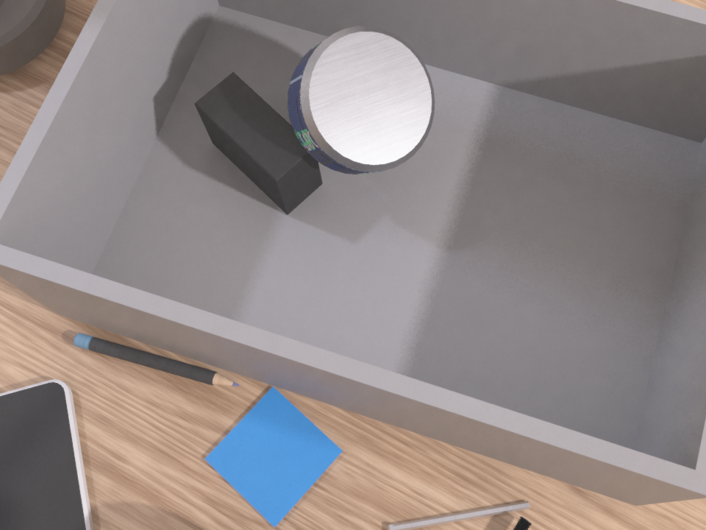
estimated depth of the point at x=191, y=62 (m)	0.57
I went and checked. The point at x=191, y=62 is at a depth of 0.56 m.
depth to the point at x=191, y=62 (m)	0.56
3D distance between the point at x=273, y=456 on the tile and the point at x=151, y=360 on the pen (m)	0.1
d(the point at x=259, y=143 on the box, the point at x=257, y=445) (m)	0.18
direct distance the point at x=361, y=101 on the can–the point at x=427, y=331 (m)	0.15
